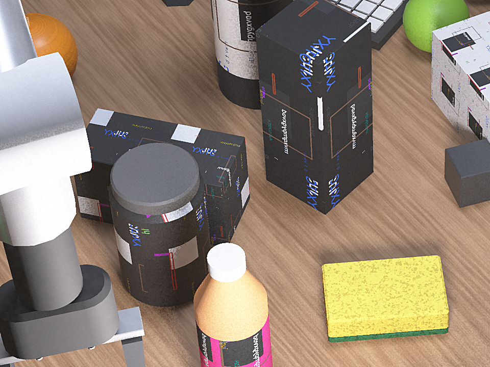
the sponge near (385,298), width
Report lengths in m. 0.07m
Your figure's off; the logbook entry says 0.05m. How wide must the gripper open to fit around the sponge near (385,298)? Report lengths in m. 0.05m
